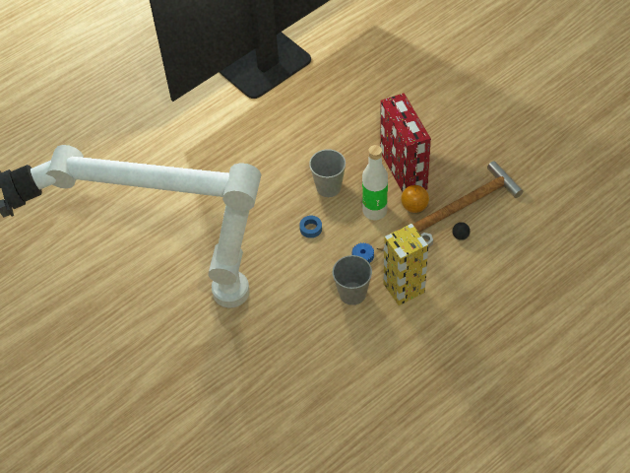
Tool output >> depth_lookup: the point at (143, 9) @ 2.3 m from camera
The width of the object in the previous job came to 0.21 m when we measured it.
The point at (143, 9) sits 2.3 m from the camera.
